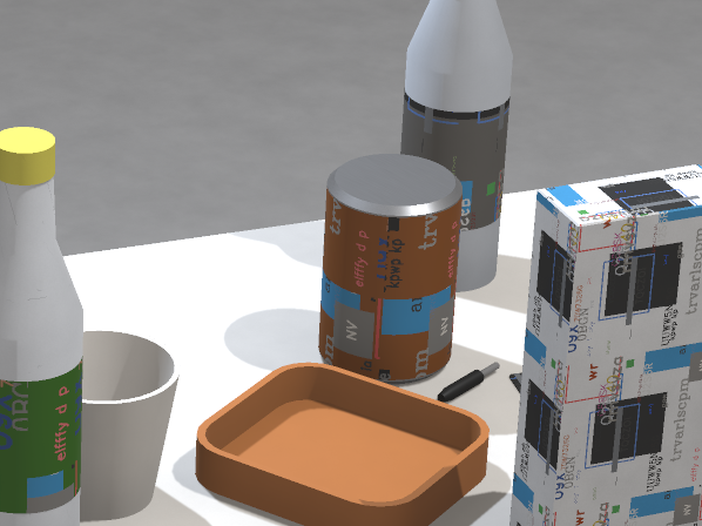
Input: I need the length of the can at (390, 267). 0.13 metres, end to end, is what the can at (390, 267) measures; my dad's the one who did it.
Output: 0.13 metres.
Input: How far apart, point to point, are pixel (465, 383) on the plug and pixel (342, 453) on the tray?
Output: It comes to 0.11 metres.
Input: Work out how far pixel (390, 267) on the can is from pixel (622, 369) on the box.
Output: I get 0.22 metres.
